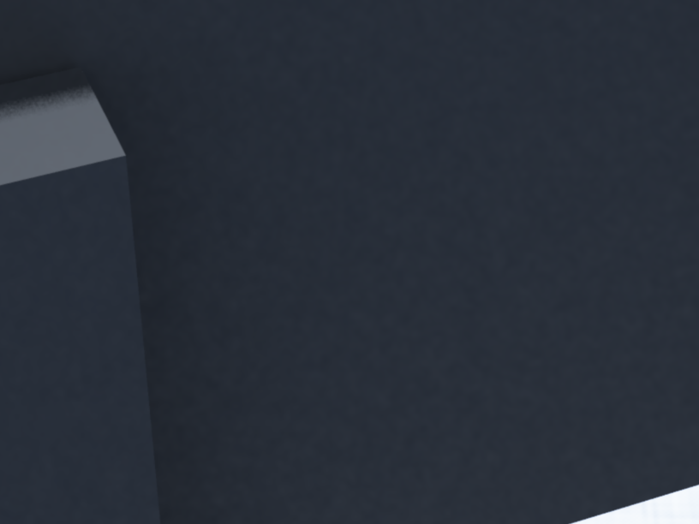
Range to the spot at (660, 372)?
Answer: about 17.8 inches
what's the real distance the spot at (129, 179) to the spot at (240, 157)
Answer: about 0.8 inches
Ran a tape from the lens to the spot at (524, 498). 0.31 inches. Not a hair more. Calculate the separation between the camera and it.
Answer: I think there's been a mix-up: it looks like 18.1 inches, not 0.31 inches.
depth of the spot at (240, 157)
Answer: about 14.8 inches
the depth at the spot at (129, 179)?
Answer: about 14.5 inches
